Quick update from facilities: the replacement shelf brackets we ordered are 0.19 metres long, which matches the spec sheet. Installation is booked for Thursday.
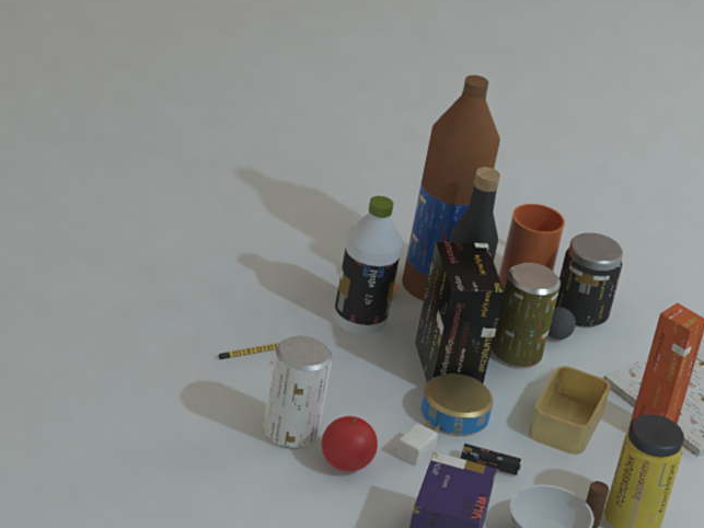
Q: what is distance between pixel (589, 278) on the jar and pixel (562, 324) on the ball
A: 0.07 metres
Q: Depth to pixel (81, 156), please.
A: 3.2 metres
